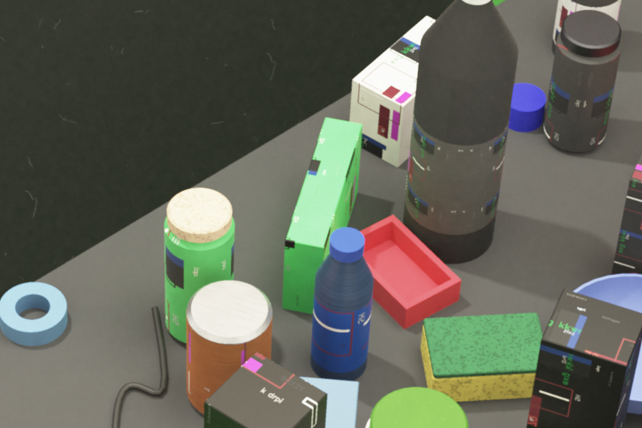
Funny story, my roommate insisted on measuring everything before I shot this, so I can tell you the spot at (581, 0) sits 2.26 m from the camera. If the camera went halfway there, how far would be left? That comes to 1.13 m.
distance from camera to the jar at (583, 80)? It's 2.16 m away.
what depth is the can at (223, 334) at The camera is 1.89 m from the can at (223, 334).
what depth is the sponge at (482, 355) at 1.98 m from the camera.
